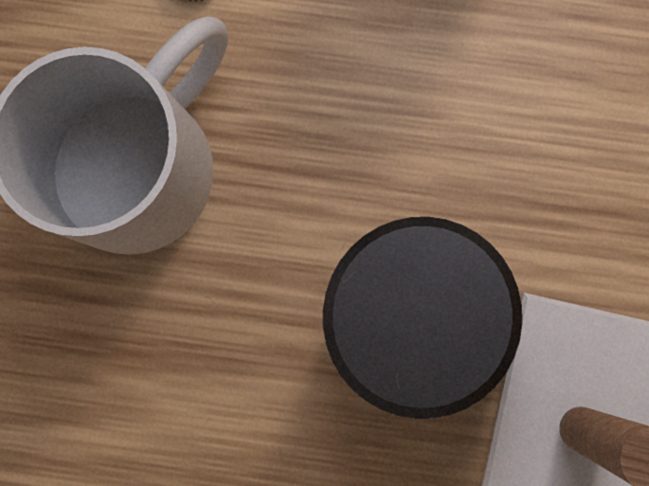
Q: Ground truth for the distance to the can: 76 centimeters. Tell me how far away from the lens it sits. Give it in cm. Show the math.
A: Depth = 76.0 cm (as stated)
There's nothing to calculate: the depth is 76.0 cm.
